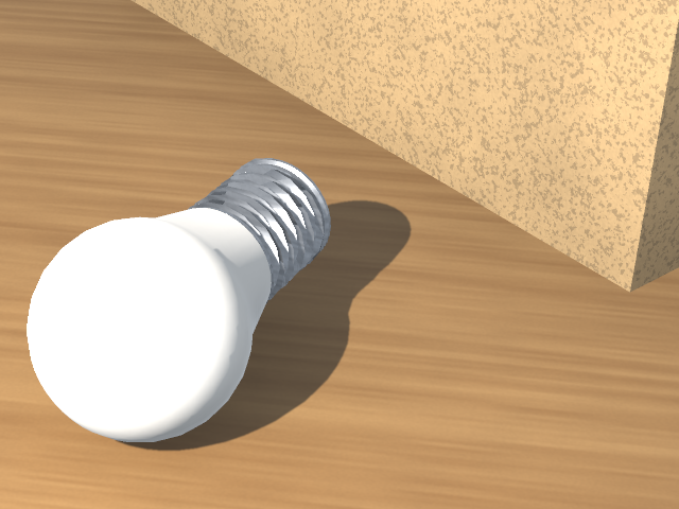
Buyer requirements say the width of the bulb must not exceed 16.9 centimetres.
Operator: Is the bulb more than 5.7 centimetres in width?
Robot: Nope
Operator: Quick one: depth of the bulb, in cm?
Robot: Roughly 31 centimetres
